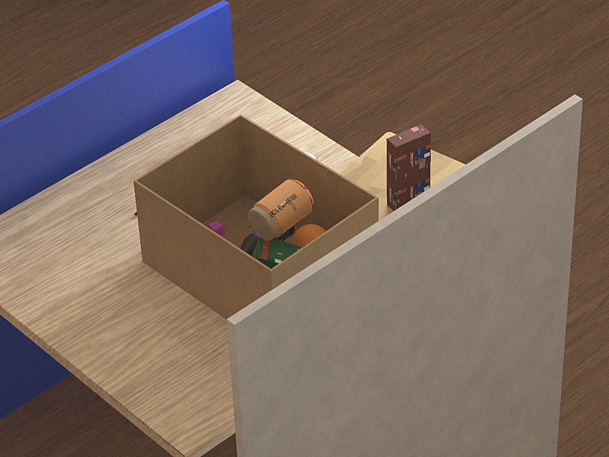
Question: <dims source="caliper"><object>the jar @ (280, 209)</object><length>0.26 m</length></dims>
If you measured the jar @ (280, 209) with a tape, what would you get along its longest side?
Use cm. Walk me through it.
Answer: Real size ≈ 26.0 cm (given)
Answer: 26.0 cm
